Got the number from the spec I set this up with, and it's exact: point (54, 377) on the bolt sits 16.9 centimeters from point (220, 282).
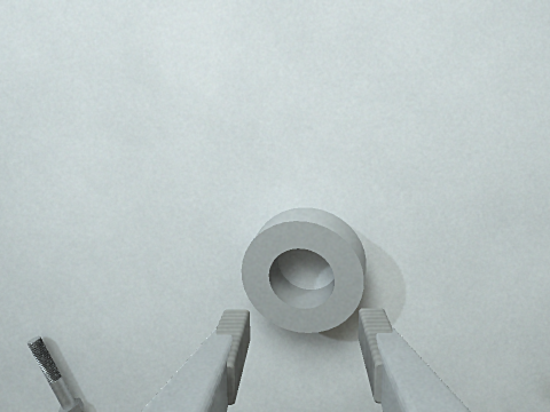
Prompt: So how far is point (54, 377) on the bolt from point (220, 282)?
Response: 16.9 centimeters.

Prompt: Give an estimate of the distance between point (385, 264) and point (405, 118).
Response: 9.6 centimeters.

